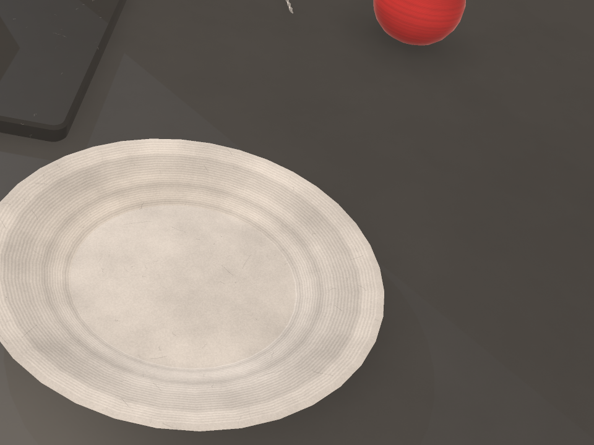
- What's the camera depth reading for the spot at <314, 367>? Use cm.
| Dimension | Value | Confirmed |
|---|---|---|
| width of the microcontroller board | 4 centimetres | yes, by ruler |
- around 37.2 centimetres
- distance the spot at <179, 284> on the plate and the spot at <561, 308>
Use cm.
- around 21.1 centimetres
